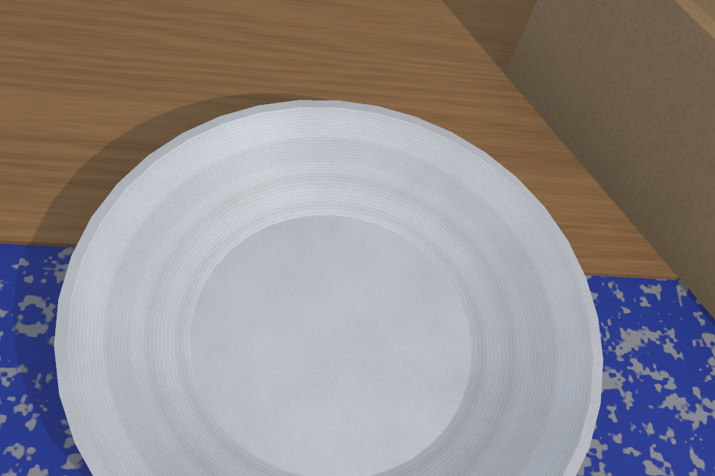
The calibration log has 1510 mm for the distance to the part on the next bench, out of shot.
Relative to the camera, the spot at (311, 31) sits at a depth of 290 mm.
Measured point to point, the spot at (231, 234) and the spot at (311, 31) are 102 mm apart.
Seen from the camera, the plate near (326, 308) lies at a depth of 226 mm.
